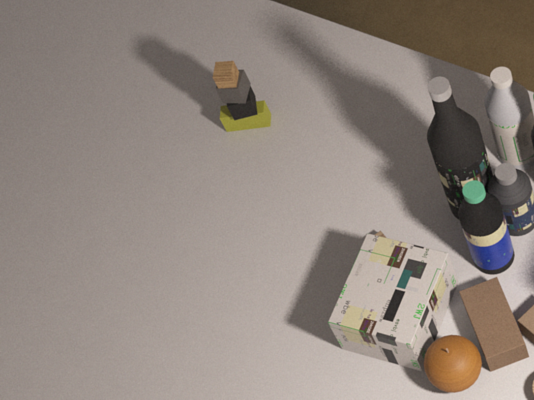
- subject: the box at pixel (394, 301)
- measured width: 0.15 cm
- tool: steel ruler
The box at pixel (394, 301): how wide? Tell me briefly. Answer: Roughly 0.15 metres. The 0.15 cm figure must have the wrong number or unit.
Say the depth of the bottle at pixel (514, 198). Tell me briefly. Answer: About 2 metres.
